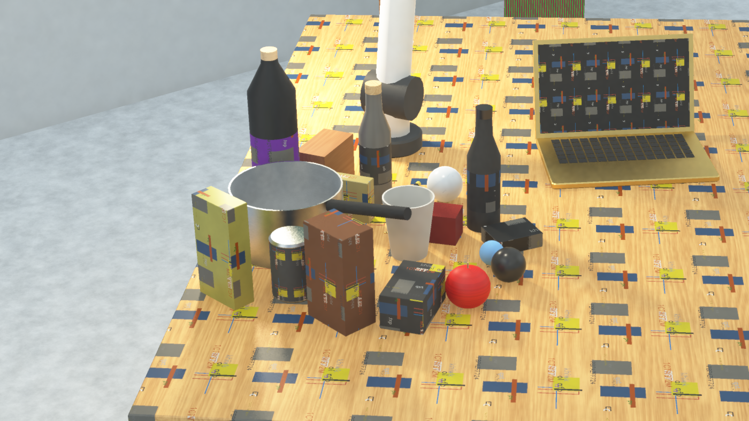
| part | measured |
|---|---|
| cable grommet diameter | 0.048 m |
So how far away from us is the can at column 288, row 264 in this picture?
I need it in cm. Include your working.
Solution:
Actual size ~ 5.8 cm
Edge pixels: (270, 265), (305, 263)
Size in pixels = sqrt((305 - 270)**2 + (265 - 263)**2) = 35 px
Focal length ~ 1520 px
Depth = focal length * actual size / size in pixels = 1520 * 5.8 / 35 = 251.9 cm
